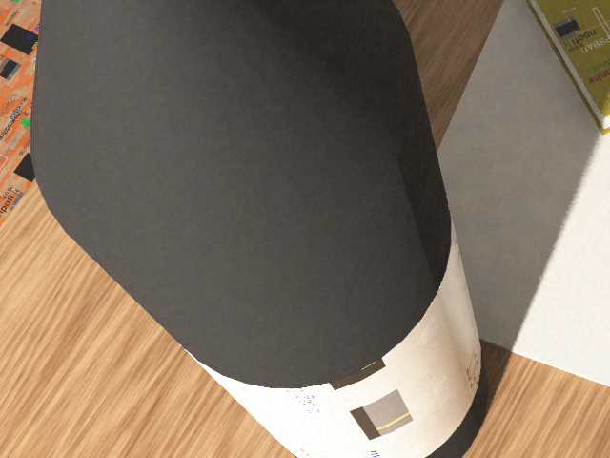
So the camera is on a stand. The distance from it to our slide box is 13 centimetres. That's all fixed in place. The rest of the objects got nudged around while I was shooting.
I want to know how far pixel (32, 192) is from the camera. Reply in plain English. Relative to the camera, pixel (32, 192) sits at a depth of 52.4 centimetres.
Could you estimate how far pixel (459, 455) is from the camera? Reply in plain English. The z-distance from the camera to pixel (459, 455) is 41.9 centimetres.
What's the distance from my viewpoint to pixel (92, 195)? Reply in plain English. Pixel (92, 195) has a depth from the camera of 21.4 centimetres.
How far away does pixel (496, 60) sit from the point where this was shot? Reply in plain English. The camera sees pixel (496, 60) at a depth of 49.4 centimetres.
